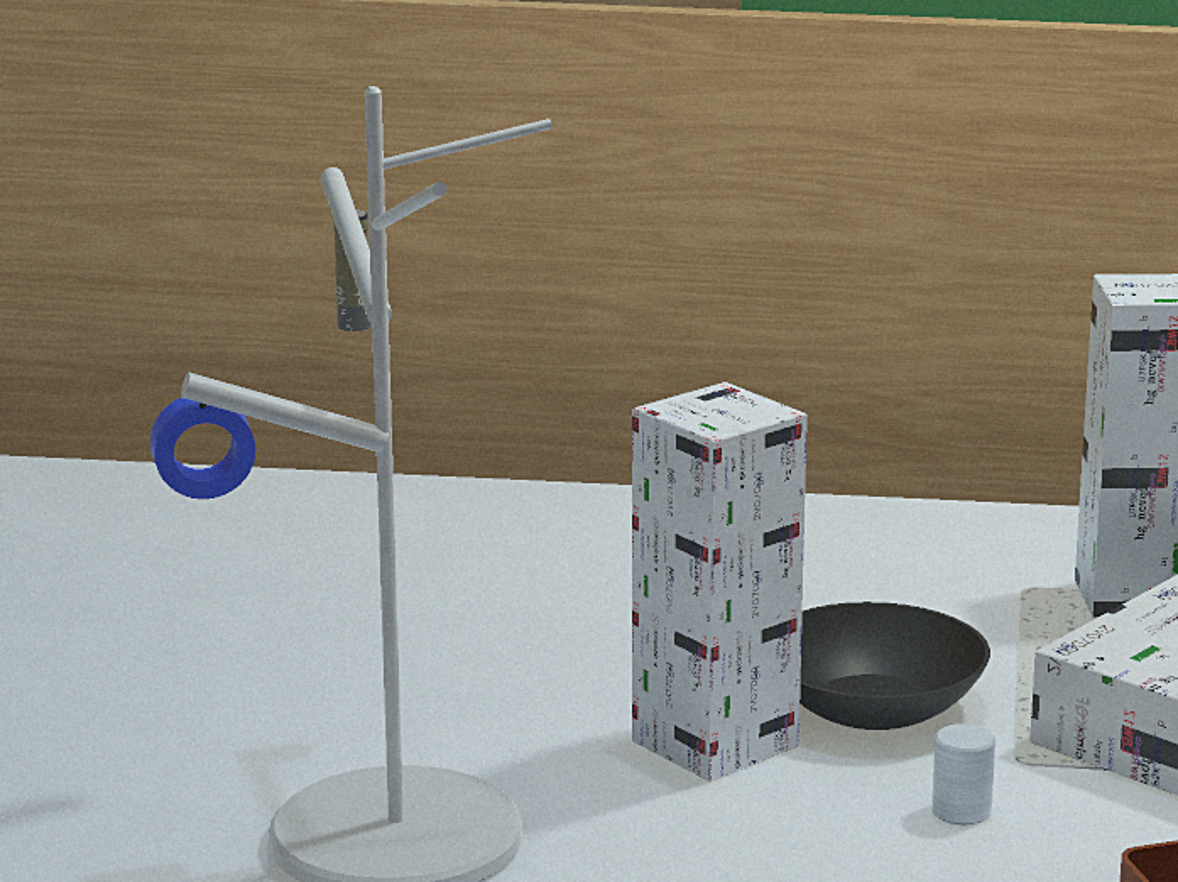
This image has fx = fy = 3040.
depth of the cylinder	5.5 ft.
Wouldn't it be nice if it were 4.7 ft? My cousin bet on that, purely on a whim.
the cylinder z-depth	5.5 ft.
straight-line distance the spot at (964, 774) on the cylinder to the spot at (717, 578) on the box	0.6 ft.
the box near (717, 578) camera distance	5.6 ft.
